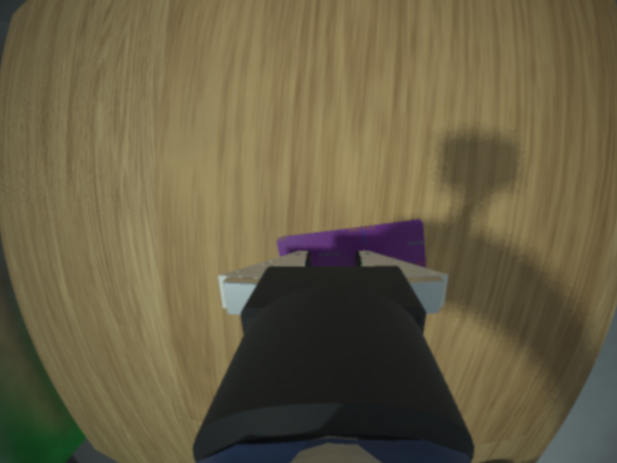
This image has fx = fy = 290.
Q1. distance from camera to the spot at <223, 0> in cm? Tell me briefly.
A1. Its depth is about 13.9 centimeters.

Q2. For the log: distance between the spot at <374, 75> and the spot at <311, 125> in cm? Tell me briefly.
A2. Around 4.6 centimeters.

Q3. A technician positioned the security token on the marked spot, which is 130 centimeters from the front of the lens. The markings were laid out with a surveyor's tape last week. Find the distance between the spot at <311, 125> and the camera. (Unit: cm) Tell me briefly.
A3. About 15.2 centimeters.

